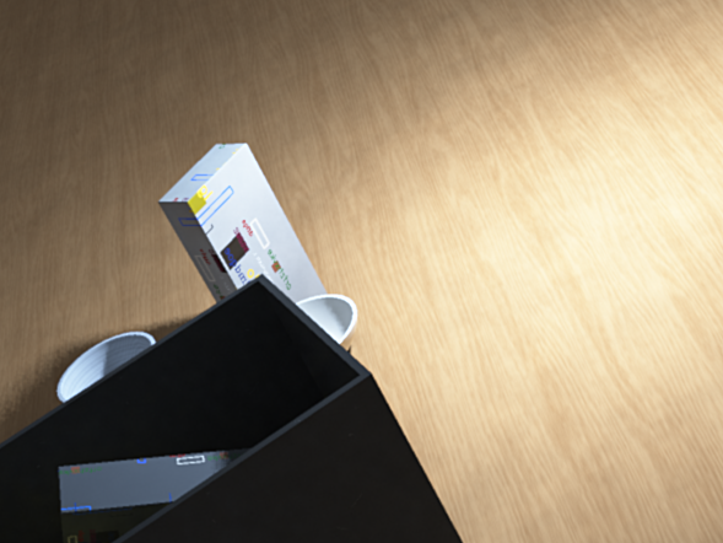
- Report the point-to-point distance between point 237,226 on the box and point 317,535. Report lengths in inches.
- 16.4 inches
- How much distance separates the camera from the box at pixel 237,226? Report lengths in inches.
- 56.6 inches
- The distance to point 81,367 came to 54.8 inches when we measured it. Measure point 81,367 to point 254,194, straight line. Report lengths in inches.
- 8.3 inches
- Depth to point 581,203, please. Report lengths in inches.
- 57.6 inches
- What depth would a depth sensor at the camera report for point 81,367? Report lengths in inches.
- 54.8 inches
